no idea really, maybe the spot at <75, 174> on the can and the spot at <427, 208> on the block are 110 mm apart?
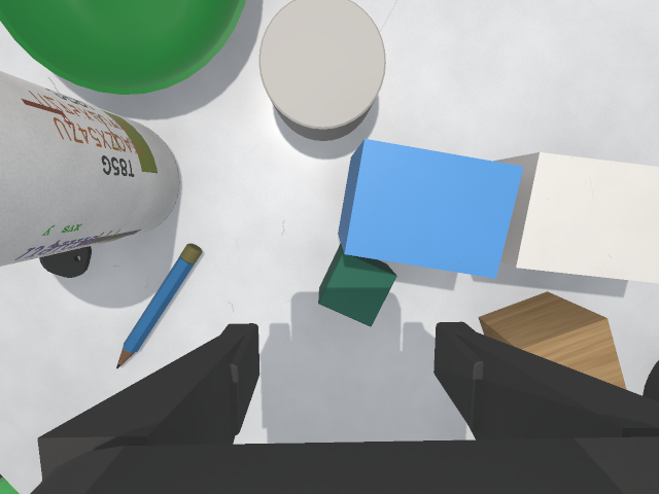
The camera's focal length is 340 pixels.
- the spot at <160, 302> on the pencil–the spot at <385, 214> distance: 146 mm
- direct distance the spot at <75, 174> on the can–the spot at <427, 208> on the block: 126 mm
